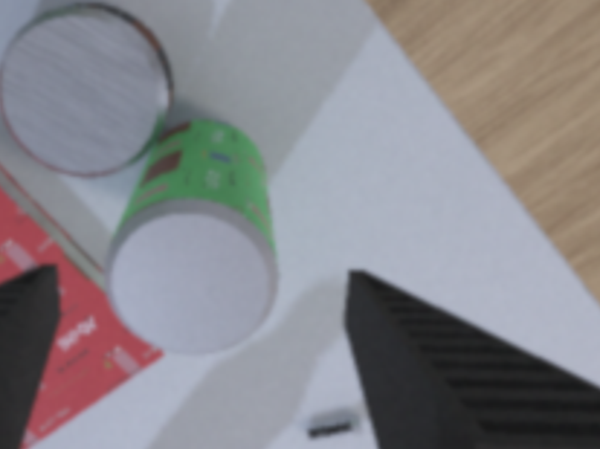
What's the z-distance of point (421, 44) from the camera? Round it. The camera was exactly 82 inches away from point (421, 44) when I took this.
82 inches
